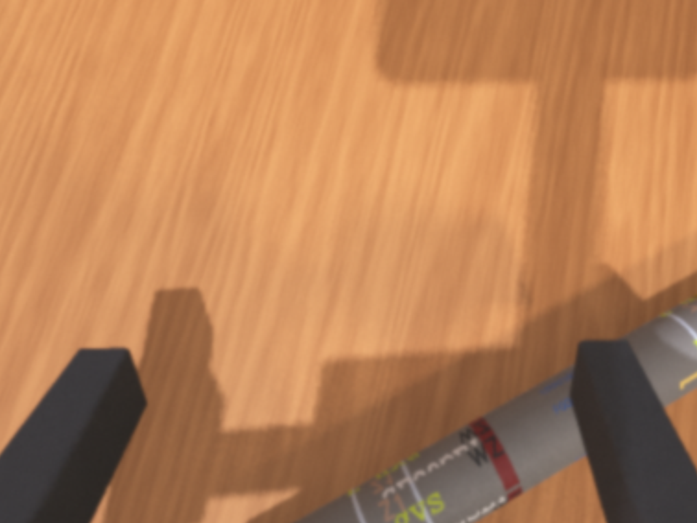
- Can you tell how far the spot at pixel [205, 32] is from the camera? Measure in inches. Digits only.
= 5.3
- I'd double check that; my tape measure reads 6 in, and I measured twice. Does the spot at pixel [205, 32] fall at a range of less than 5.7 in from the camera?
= no
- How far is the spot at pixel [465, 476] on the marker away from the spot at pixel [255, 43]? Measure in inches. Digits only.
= 4.4
